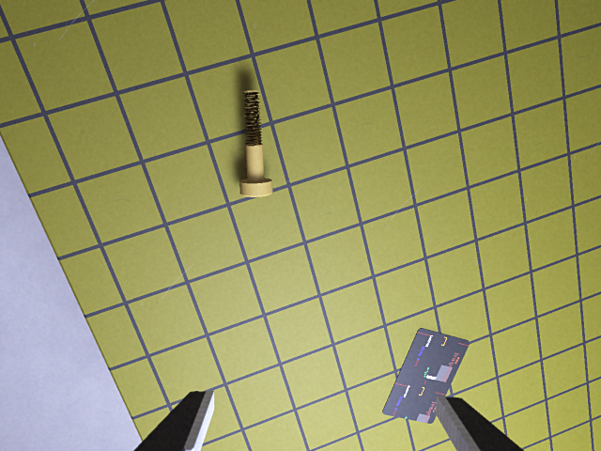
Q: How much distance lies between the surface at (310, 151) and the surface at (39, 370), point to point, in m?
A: 0.9 metres
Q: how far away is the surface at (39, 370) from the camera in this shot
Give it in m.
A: 0.94 metres
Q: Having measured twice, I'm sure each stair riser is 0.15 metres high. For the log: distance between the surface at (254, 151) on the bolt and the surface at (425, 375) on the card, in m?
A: 0.251 metres
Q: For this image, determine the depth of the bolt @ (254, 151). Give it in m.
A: 0.303 metres
